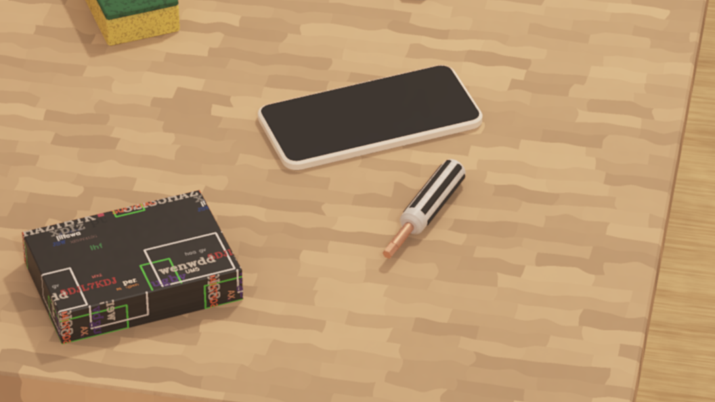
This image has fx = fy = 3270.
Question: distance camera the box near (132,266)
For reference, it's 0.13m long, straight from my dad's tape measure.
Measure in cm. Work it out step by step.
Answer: True span = 13.0 cm (from the question)
Opposite edges: (37, 289), (227, 242)
Apparent span = √((227 − 37)² + (289 − 242)²) = 196 px
Distance from the camera = focal length × true span ÷ apparent span = 3270 × 13.0 ÷ 196 = 216.9 cm
